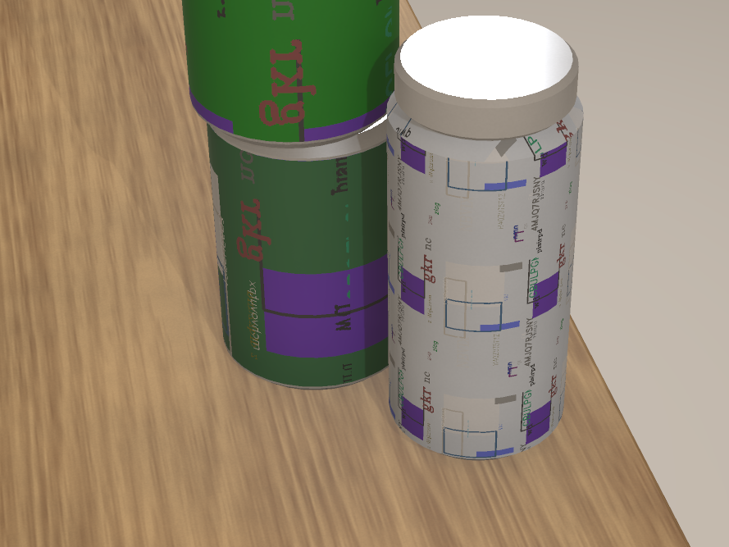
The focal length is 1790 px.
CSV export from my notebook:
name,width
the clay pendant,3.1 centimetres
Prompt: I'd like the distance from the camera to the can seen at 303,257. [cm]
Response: 63.6 centimetres

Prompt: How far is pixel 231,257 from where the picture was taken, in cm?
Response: 65.4 centimetres

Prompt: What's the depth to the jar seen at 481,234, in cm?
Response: 57.8 centimetres

